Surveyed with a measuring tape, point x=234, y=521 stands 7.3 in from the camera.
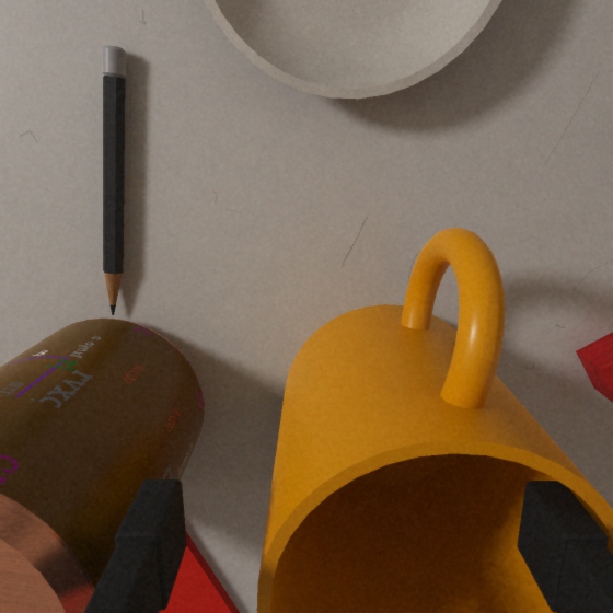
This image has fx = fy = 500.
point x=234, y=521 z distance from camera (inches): 7.3
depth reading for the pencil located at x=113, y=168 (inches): 5.8
